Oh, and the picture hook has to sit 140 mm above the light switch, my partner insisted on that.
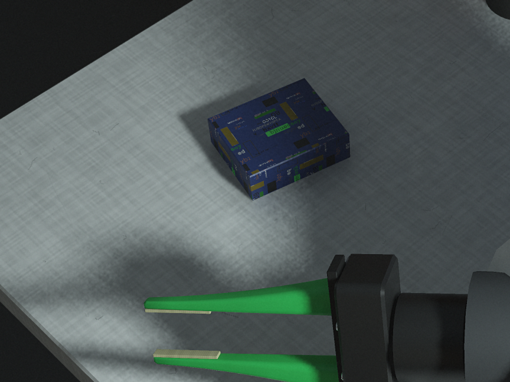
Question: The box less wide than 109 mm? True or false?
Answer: True.

